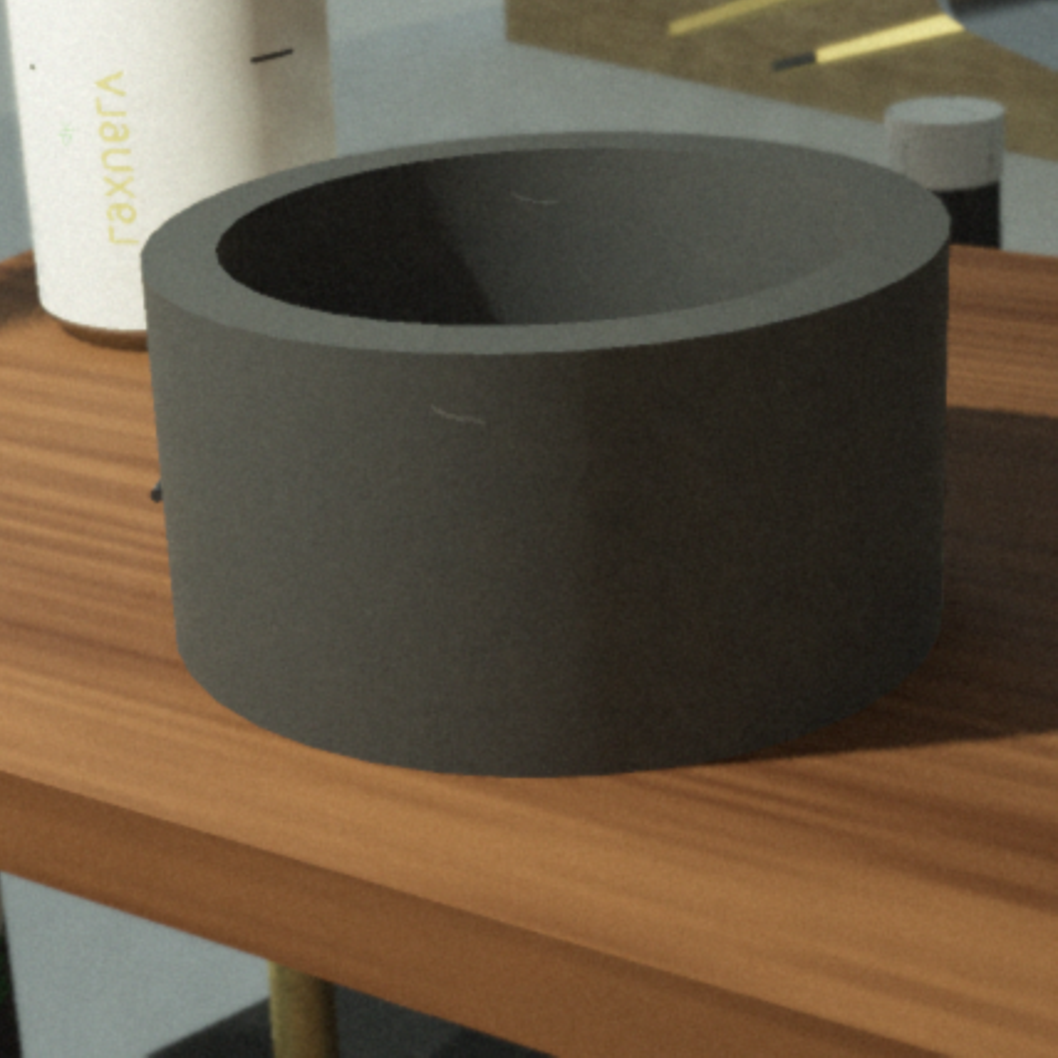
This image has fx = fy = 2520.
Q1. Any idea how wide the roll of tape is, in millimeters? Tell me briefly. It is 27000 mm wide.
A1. That 27000 mm doesn't fit this picture. I'd estimate 89 mm.

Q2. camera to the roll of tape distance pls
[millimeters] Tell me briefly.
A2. Roughly 257 mm from the viewpoint.

